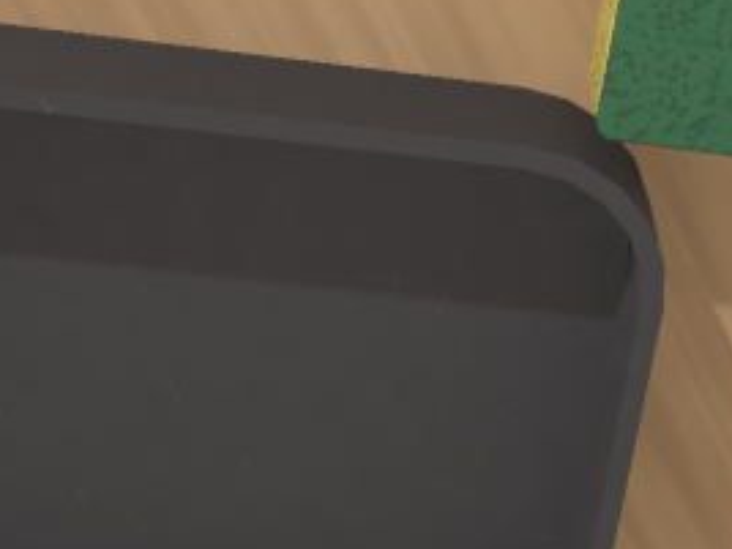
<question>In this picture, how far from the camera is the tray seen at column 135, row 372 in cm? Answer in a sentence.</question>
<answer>The range from the camera to the tray seen at column 135, row 372 is 35.7cm.</answer>
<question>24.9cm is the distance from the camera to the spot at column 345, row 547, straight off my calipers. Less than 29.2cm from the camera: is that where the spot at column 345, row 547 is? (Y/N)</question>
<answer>Y.</answer>
